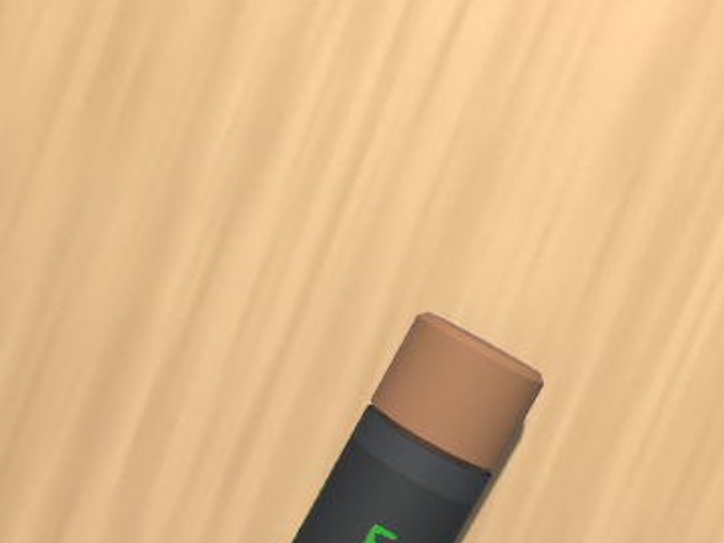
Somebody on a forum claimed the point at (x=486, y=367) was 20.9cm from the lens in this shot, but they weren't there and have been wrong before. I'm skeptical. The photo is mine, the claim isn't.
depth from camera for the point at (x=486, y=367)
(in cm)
14.5cm
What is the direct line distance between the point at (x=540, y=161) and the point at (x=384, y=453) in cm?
4.6cm
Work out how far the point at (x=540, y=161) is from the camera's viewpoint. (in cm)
16.3cm
